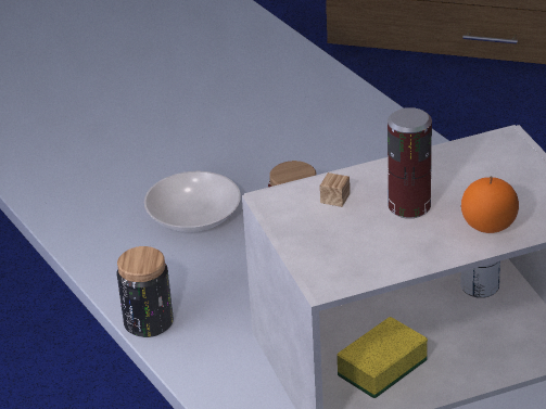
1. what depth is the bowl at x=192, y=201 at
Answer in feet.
Somewhere near 8 feet.
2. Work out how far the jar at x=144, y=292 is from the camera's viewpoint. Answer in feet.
7 feet, roughly.
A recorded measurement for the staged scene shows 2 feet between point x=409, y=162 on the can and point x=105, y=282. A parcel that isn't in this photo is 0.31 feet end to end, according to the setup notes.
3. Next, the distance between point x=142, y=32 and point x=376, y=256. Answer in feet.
4 feet
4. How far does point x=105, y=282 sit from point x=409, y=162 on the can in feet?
It comes to 2 feet.
